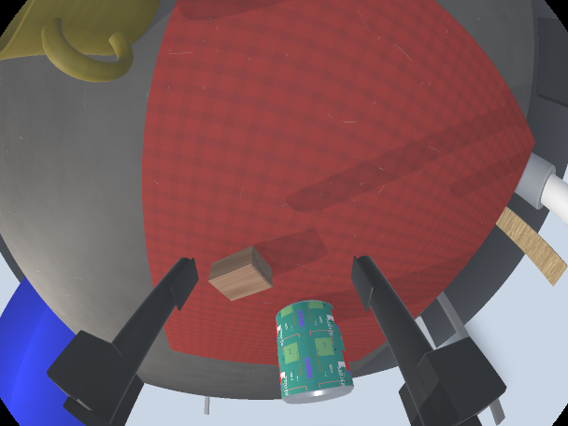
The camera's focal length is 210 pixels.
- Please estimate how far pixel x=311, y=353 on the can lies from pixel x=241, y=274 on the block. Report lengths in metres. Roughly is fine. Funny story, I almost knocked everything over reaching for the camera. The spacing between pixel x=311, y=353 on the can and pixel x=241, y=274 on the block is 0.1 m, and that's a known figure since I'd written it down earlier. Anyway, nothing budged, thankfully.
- 0.1 m
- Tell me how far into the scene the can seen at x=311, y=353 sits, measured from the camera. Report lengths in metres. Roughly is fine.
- 0.16 m
